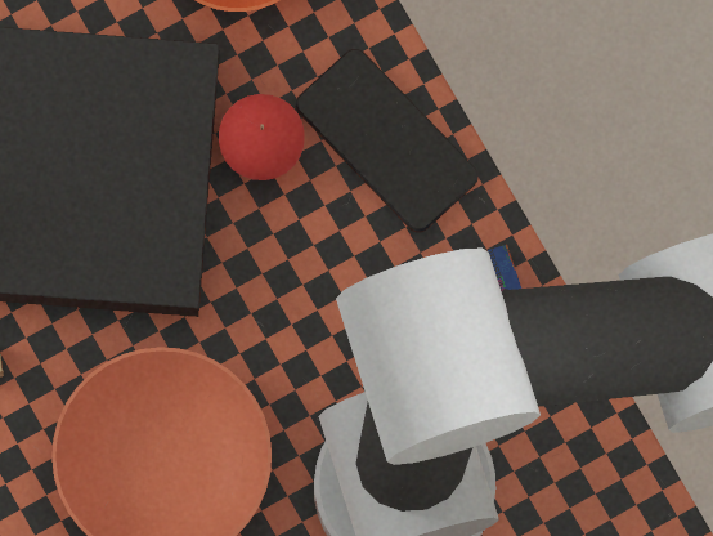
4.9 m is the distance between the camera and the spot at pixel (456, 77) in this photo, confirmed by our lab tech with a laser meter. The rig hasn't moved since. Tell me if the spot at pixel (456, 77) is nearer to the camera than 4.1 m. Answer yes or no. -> No
